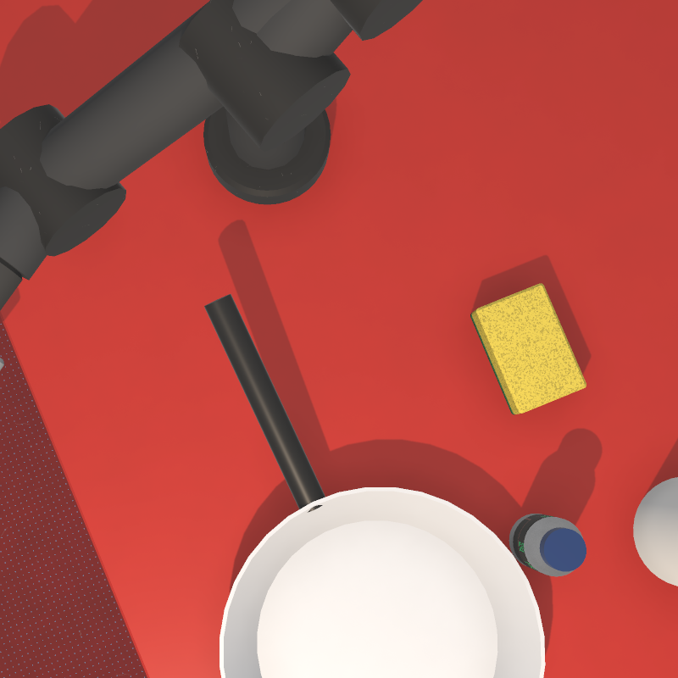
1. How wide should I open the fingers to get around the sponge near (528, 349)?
~61 millimetres.
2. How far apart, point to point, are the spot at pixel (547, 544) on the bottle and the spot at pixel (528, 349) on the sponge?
~155 millimetres.
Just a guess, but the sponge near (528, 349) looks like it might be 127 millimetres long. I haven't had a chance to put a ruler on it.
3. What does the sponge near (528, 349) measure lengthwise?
~86 millimetres.
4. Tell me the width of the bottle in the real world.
~41 millimetres.
